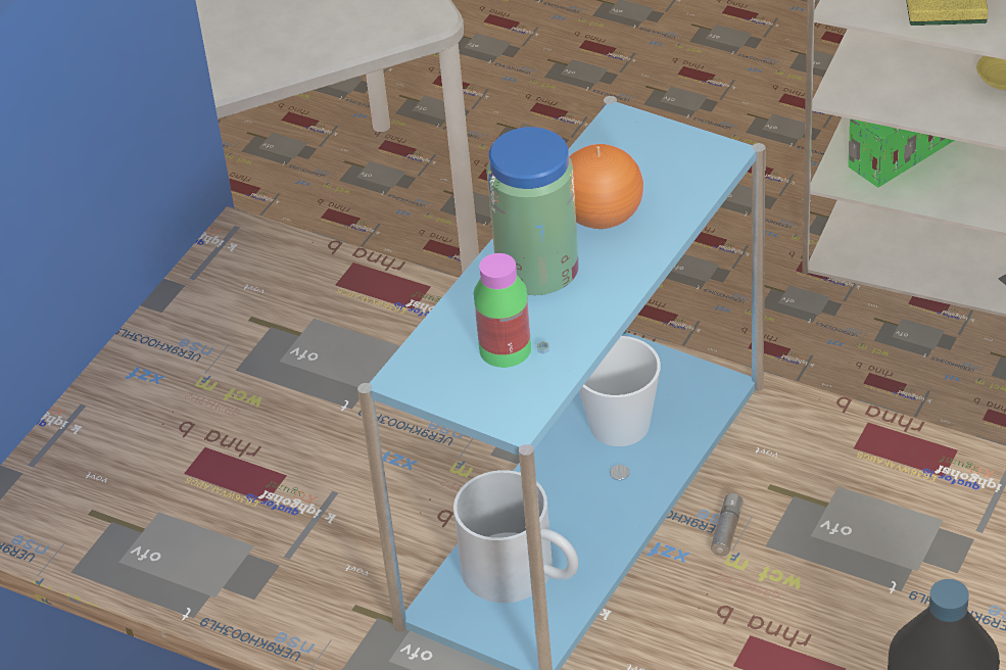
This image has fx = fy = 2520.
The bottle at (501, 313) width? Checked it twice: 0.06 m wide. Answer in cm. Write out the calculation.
Physical size ≈ 6.0 cm (given)
There's nothing to calculate: the width is 6.0 cm.
